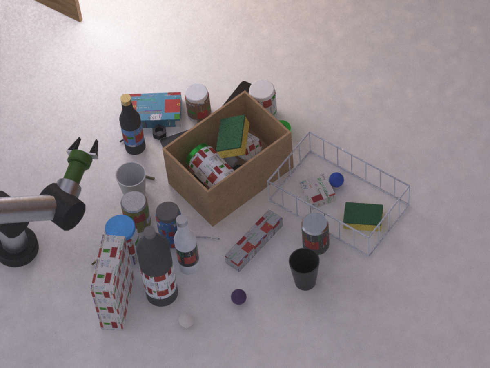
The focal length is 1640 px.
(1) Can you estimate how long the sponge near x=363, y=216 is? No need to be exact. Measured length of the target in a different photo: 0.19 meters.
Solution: approx. 0.1 meters
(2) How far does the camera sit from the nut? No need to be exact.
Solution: approx. 4.8 meters
